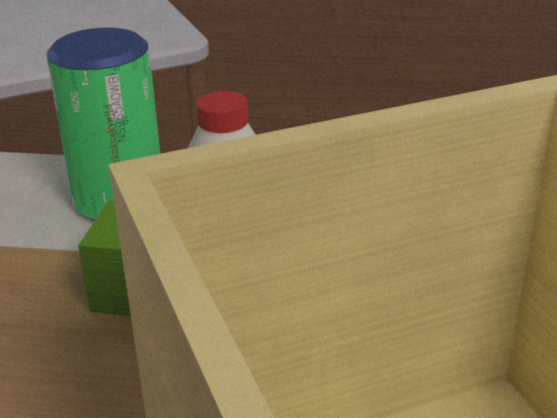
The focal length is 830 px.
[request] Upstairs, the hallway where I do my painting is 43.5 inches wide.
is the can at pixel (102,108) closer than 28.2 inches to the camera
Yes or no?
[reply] Yes
